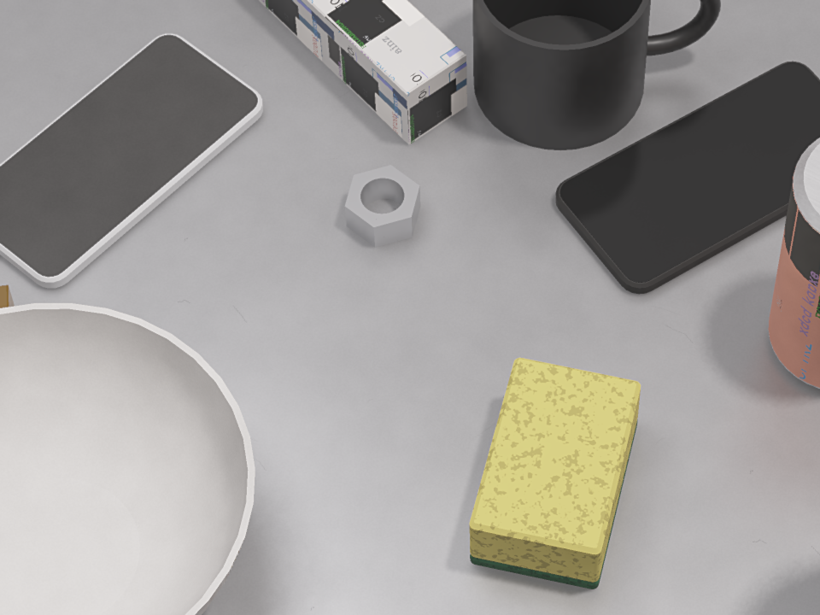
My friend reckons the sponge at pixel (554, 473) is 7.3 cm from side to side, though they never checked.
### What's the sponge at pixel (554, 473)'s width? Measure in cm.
It's about 5.9 cm across.

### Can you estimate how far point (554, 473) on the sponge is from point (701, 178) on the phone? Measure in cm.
Estimated: 19.4 cm.

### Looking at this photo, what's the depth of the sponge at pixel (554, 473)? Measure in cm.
About 108.1 cm.

